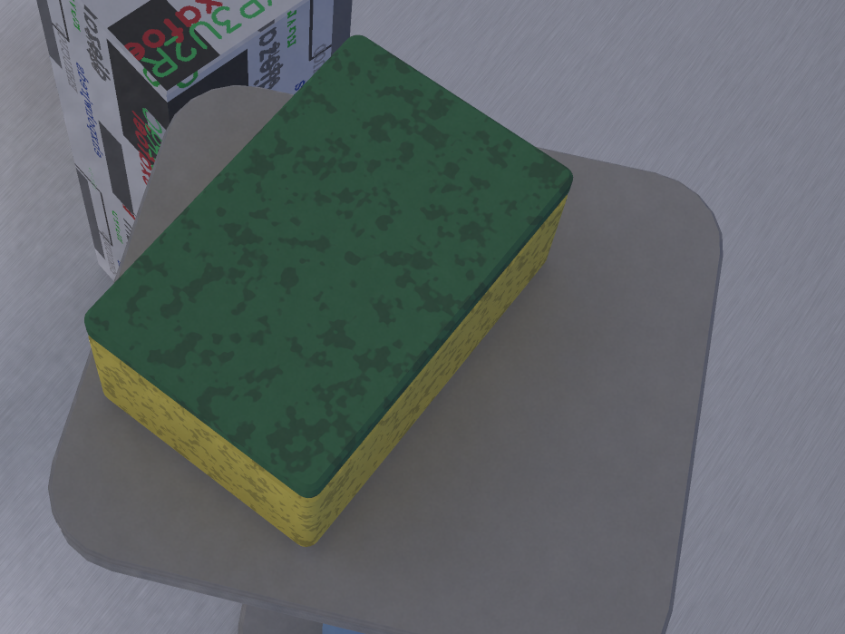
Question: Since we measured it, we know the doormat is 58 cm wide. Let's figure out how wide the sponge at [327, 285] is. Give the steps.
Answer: Depth ≈ 32.2 cm
Opposite edges: (212, 180), (451, 375)
Apparent size = sqrt((451 - 212)^2 + (375 - 180)^2) = 308 px
Focal length ≈ 1510 px
Real size = depth * apparent size / focal length = 32.2 * 308 / 1510 = 6.6 cm
